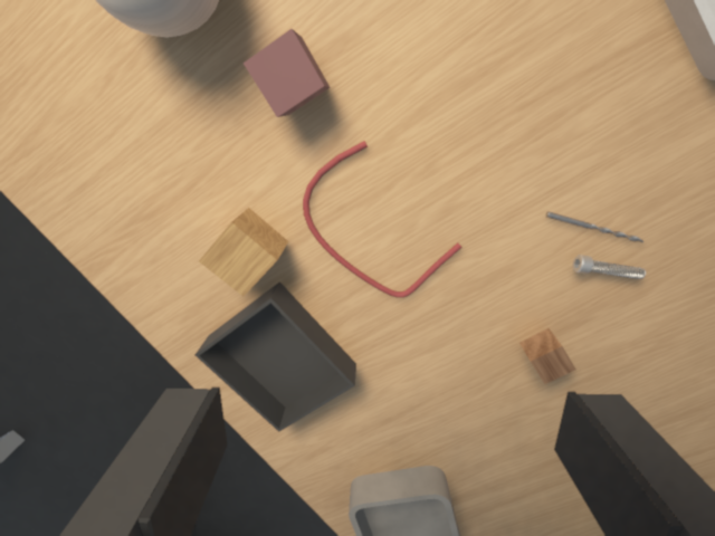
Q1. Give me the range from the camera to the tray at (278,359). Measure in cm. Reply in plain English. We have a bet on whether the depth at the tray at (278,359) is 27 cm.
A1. The camera is separated from the tray at (278,359) by 31.4 cm.

